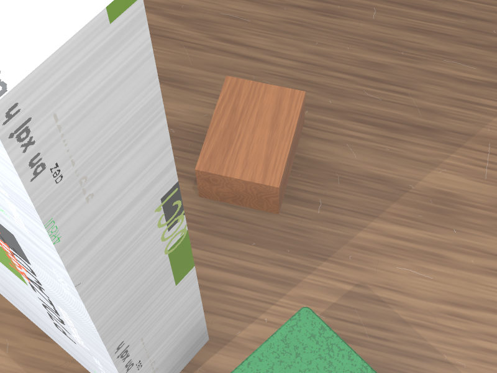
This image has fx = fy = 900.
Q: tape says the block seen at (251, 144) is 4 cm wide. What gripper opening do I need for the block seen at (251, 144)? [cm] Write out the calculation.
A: Actual size = 4.0 cm, as given
Answer: 4.0 cm
